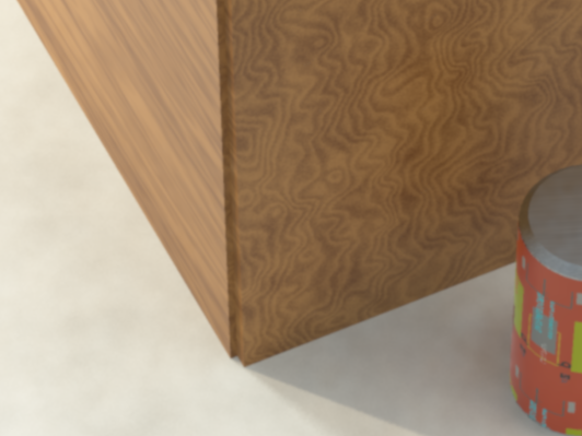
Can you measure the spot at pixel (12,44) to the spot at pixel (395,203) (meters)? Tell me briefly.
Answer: I'd say 0.26 m.
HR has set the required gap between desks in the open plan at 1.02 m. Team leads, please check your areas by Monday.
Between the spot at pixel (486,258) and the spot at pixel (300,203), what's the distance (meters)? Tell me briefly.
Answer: Roughly 0.13 m.
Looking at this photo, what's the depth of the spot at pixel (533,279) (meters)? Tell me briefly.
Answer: 1.59 m.
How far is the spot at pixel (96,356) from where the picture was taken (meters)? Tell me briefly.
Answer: It's 1.7 m away.
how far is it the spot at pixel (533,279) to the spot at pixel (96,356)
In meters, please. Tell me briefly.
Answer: My estimate is 0.22 m.
